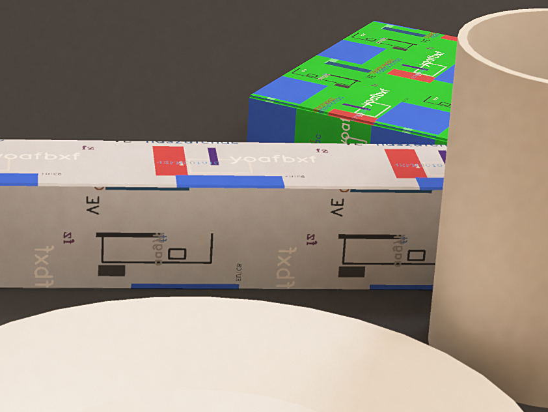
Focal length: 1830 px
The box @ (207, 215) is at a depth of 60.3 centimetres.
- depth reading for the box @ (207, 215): 60.3 centimetres
